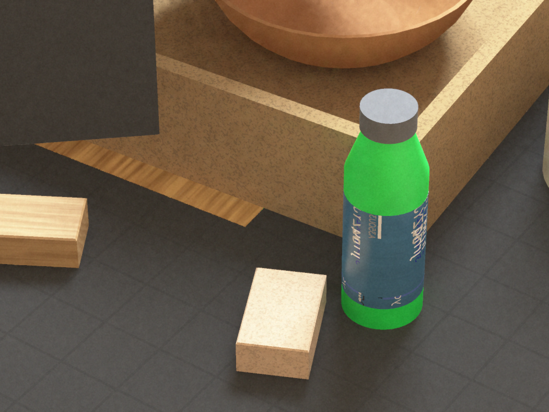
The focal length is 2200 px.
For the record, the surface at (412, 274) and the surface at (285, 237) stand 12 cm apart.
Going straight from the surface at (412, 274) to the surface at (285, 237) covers 12 cm.
